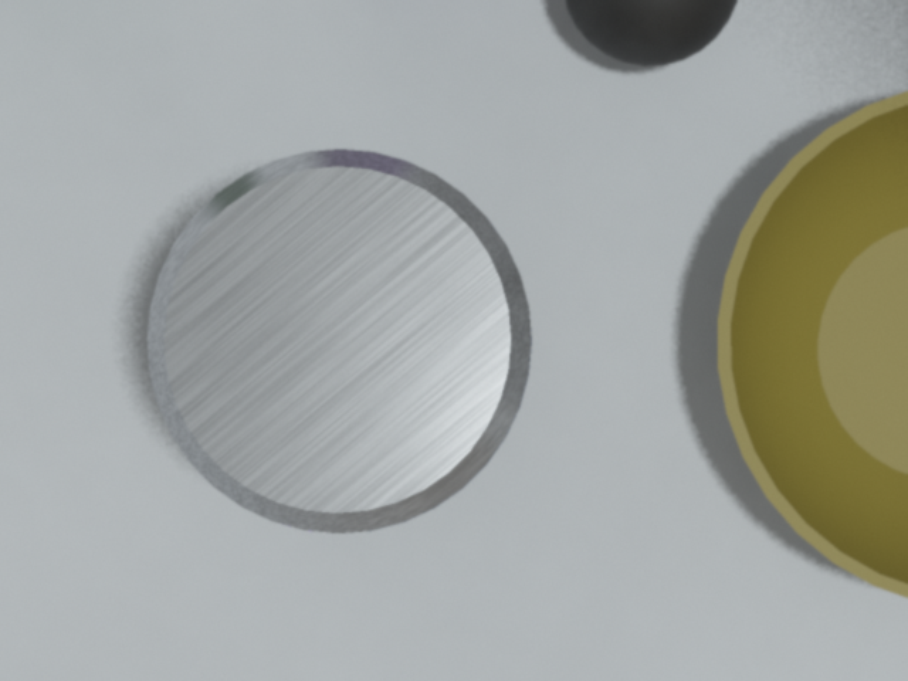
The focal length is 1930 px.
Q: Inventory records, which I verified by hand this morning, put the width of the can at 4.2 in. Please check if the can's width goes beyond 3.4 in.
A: Yes.
